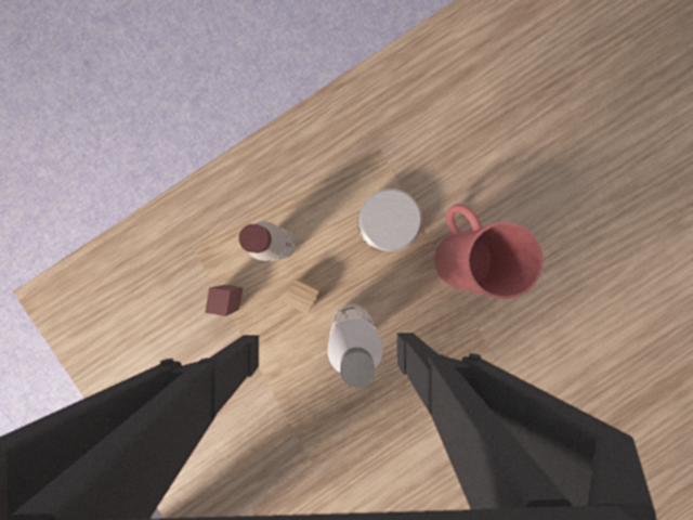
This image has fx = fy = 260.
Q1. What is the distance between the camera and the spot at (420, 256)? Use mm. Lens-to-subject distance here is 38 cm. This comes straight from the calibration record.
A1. Depth: 380 millimetres.

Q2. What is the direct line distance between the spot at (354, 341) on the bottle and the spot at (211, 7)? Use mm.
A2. Straight line: 1662 millimetres.

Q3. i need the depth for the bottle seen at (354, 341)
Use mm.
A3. That's 243 millimetres.

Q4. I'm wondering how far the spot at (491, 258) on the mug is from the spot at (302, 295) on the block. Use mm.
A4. 276 millimetres

